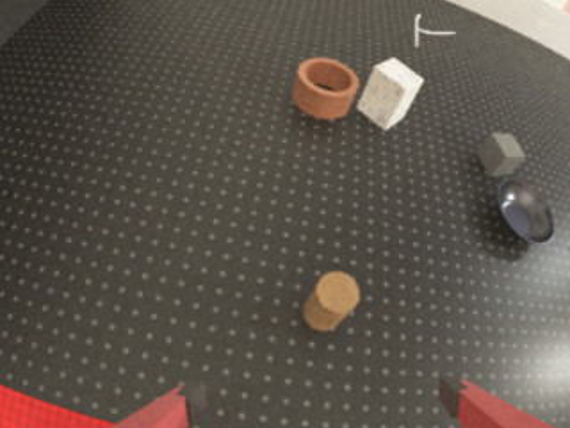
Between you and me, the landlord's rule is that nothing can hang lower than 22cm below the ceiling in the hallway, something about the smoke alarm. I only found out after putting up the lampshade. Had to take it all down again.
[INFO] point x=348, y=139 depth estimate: 57.5cm
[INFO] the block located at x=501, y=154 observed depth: 56.2cm
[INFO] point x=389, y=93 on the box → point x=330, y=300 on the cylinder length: 34.8cm
